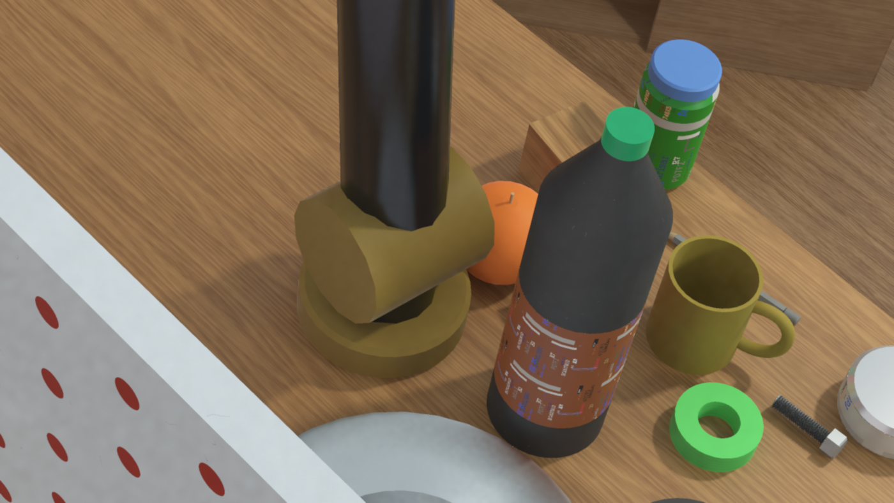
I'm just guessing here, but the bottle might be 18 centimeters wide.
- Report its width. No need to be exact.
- About 9 centimeters.
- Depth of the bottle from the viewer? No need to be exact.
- Maybe 118 centimeters.
